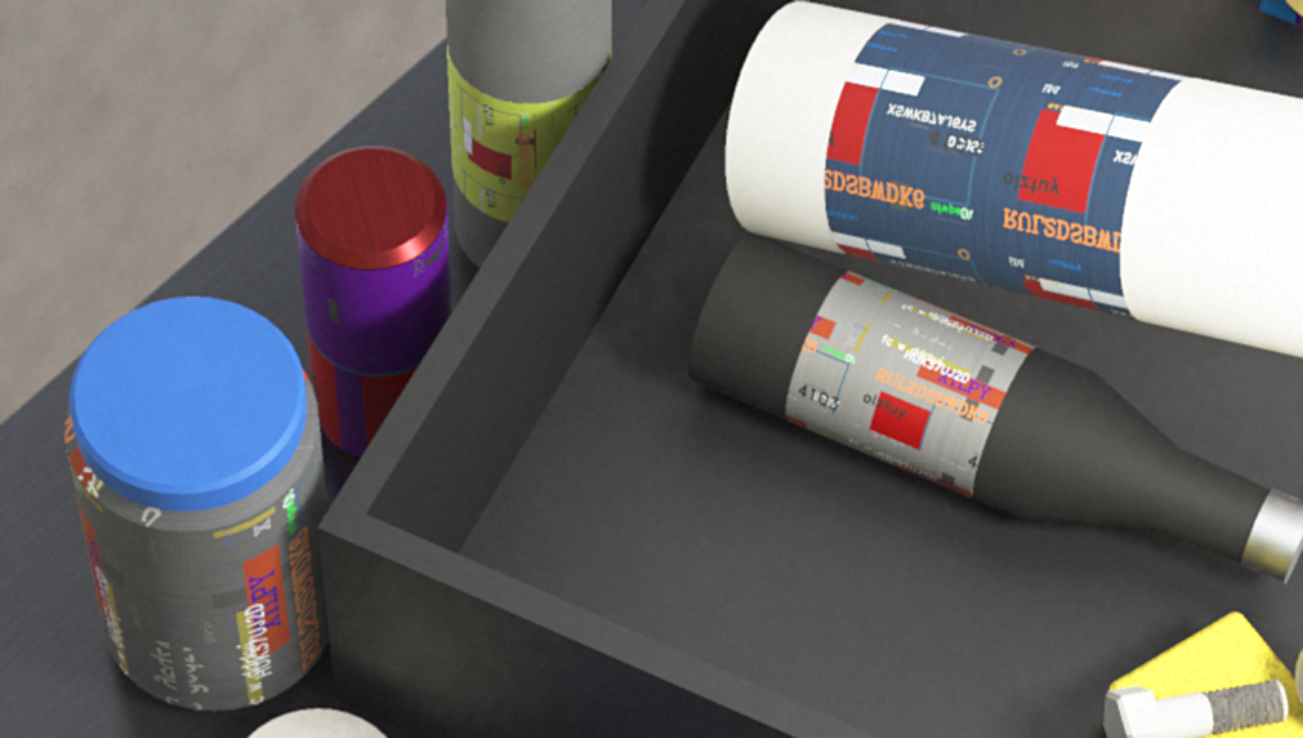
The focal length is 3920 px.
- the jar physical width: 8 centimeters
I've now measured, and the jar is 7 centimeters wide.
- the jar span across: 7 centimeters
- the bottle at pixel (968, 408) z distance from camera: 120 centimeters
